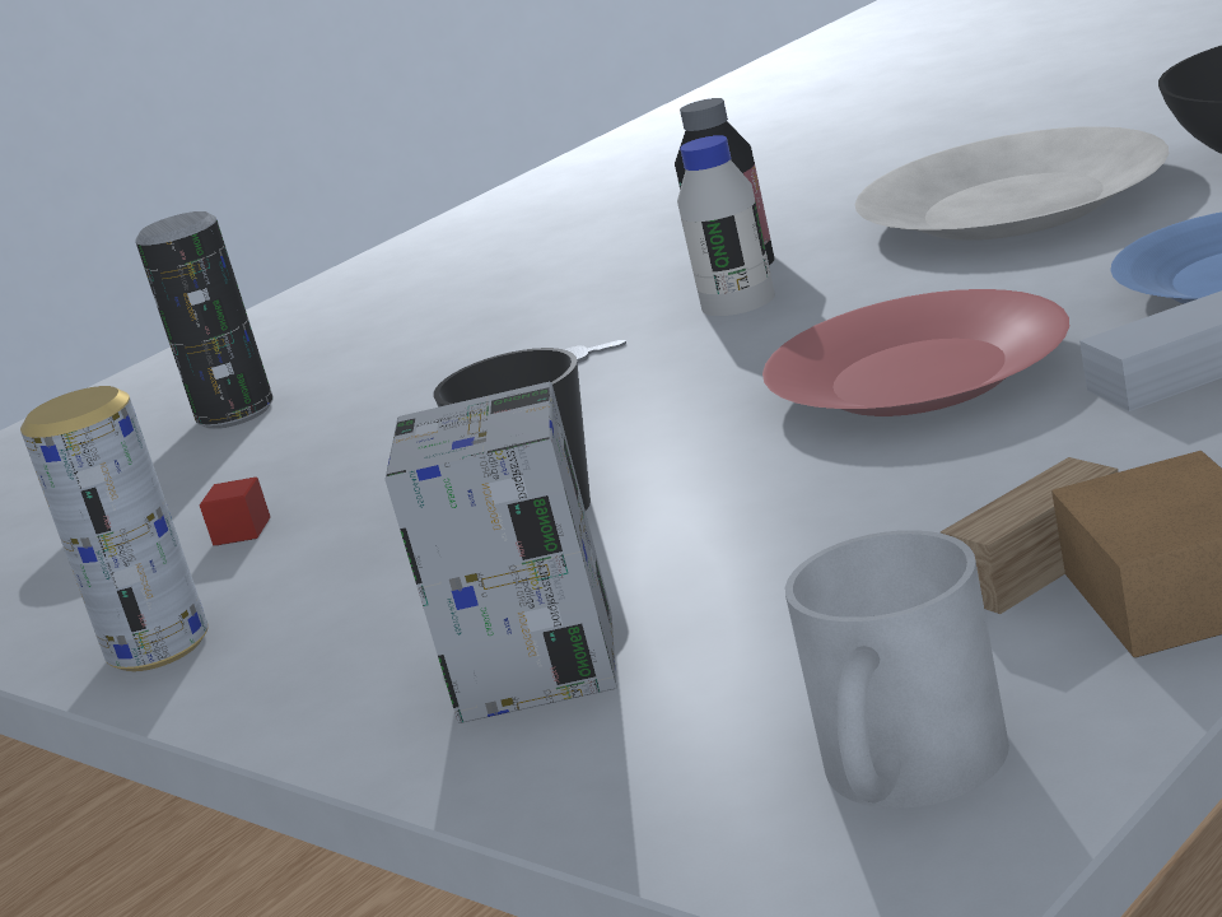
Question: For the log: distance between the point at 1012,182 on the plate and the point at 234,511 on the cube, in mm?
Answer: 603 millimeters

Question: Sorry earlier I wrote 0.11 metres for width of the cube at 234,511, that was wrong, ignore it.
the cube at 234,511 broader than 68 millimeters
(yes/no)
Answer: No

